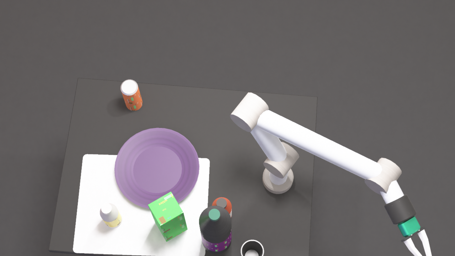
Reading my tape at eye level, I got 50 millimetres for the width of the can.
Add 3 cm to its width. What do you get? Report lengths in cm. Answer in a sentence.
It works out to 8 cm.
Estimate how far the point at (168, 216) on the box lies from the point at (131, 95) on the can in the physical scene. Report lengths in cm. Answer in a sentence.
The point at (131, 95) on the can and the point at (168, 216) on the box are 41 cm apart.
